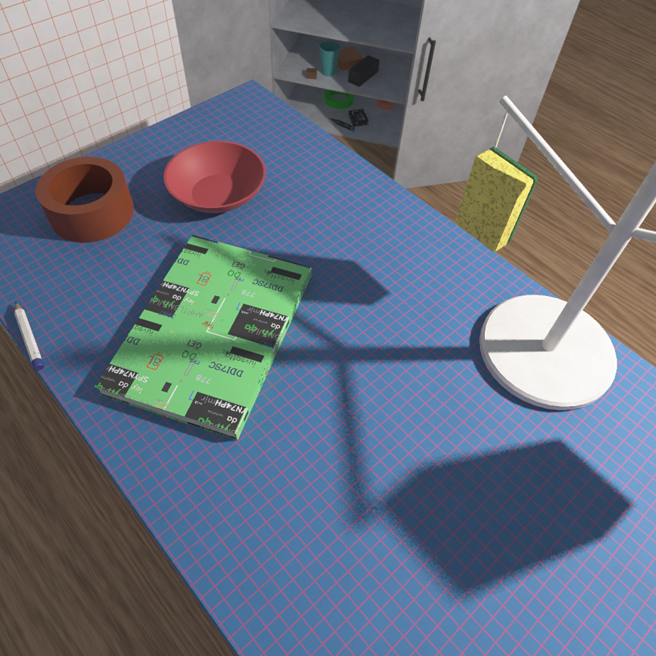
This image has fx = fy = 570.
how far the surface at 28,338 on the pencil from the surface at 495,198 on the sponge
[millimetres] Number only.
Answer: 504
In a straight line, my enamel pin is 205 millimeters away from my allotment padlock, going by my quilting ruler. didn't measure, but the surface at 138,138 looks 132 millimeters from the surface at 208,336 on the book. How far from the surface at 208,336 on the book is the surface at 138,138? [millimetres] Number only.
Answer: 387
